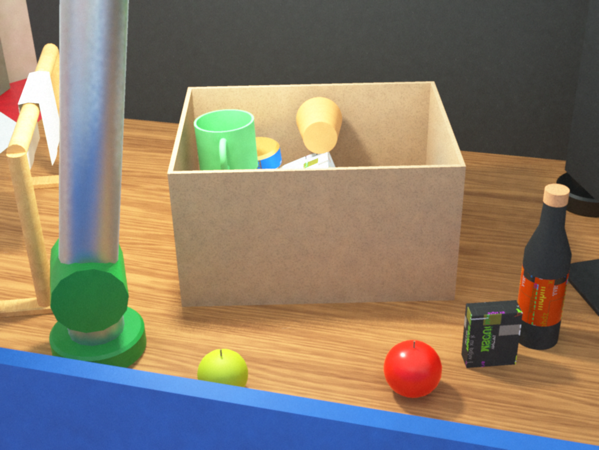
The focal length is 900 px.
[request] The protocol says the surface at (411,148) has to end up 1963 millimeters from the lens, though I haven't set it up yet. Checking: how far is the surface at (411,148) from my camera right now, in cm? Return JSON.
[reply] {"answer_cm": 151.4}
